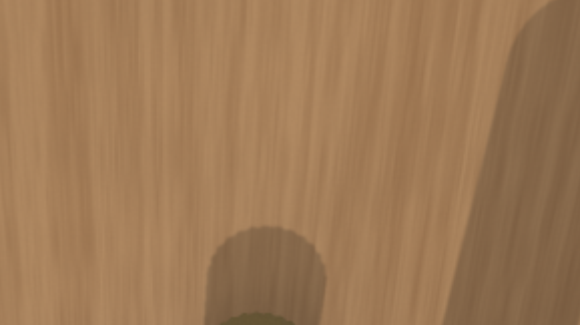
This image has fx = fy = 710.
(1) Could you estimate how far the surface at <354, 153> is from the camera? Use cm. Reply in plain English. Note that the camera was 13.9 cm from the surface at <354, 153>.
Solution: The scene depth at the surface at <354, 153> is 13.9 cm.
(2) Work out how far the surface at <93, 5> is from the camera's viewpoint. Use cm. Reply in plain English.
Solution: Seen from the camera, the surface at <93, 5> lies at a depth of 12.6 cm.
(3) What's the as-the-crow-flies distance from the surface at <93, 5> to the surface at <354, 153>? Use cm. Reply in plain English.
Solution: Going straight from the surface at <93, 5> to the surface at <354, 153> covers 5.6 cm.
